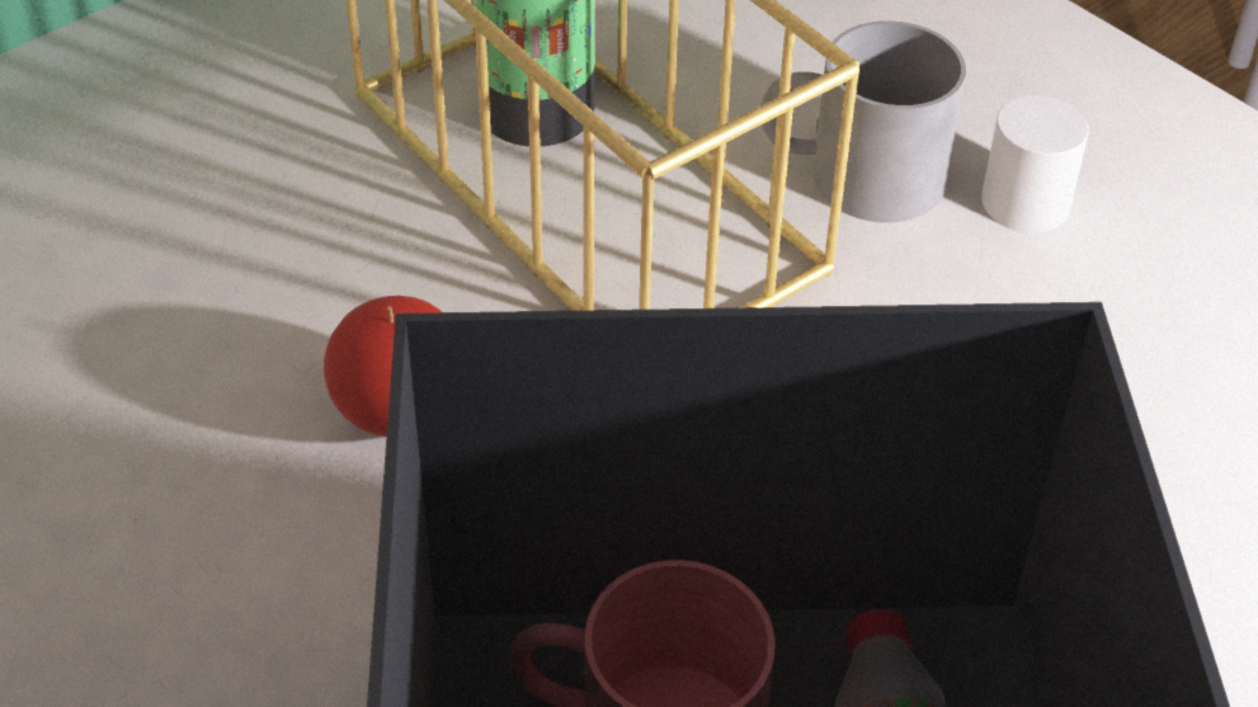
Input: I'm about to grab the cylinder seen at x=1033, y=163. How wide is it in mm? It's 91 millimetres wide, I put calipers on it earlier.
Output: 91
